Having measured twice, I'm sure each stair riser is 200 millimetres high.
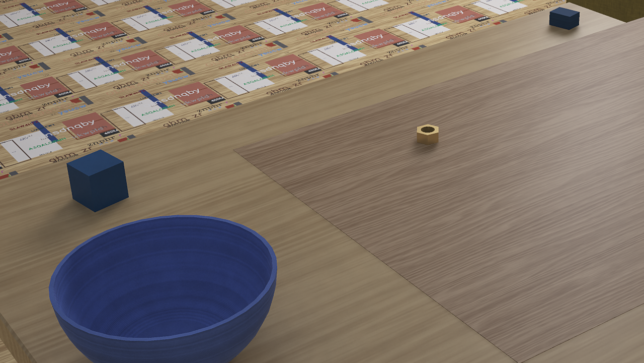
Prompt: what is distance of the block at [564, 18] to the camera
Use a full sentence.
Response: Relative to the camera, the block at [564, 18] sits at a depth of 1231 millimetres.

